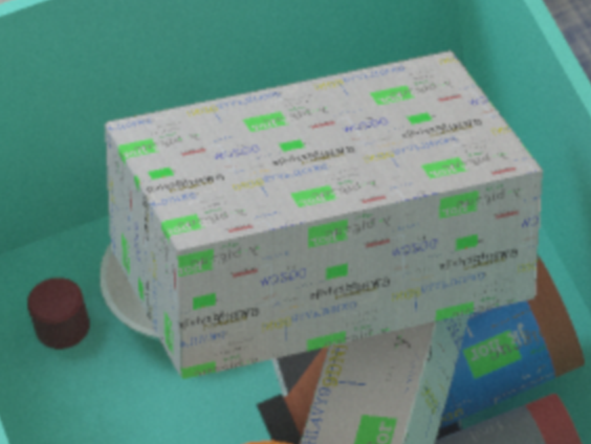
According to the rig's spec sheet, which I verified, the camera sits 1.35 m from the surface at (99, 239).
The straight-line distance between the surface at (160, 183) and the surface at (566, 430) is 0.2 m.
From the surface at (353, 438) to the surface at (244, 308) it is 0.08 m.
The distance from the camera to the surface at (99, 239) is 1.35 m.
